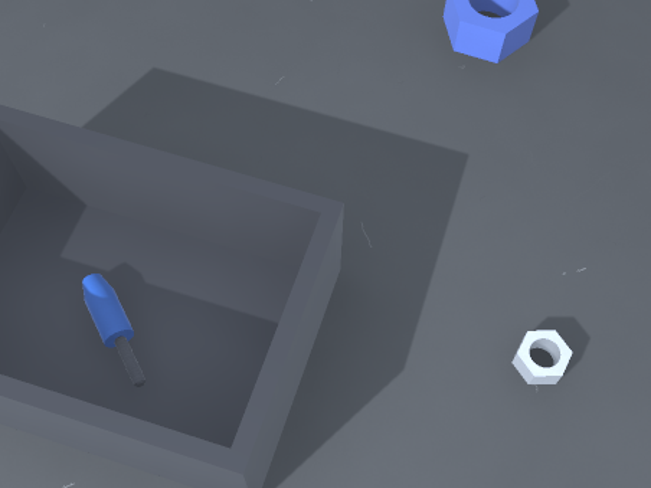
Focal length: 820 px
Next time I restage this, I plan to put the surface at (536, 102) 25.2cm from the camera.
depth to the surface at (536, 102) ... 32.7cm
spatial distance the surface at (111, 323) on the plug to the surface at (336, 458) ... 8.4cm
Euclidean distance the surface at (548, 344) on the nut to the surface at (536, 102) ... 10.5cm
